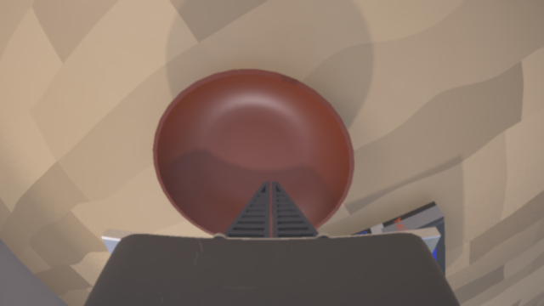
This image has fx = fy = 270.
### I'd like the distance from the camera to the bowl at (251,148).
Roughly 18.3 centimeters

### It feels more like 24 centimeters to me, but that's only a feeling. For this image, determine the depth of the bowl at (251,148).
Roughly 18.3 centimeters

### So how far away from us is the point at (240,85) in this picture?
Roughly 15.2 centimeters

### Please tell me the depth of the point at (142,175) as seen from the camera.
Roughly 20.3 centimeters

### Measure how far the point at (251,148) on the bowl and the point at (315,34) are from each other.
Roughly 8.5 centimeters

